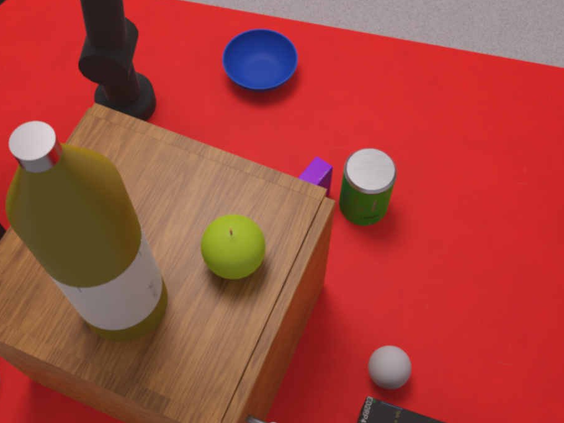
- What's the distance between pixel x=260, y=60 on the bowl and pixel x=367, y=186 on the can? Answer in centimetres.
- about 35.4 centimetres
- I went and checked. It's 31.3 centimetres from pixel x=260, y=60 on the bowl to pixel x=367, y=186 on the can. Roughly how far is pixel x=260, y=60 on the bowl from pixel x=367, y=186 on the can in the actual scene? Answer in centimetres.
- 31.3 centimetres
